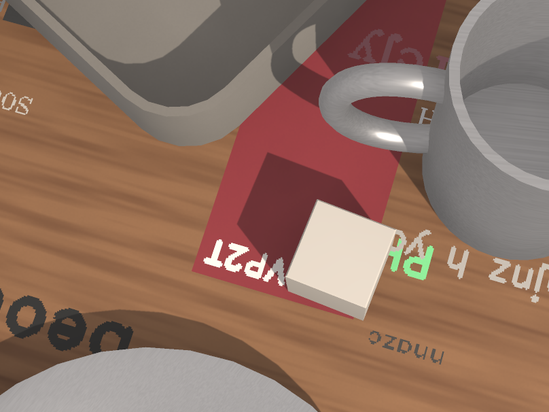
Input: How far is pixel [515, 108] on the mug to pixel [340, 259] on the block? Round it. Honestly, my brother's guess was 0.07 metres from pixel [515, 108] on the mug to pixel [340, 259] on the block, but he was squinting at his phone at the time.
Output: 0.09 metres
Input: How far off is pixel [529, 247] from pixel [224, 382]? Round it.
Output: 0.11 metres
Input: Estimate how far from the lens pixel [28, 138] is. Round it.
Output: 0.38 metres
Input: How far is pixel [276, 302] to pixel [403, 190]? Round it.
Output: 0.06 metres
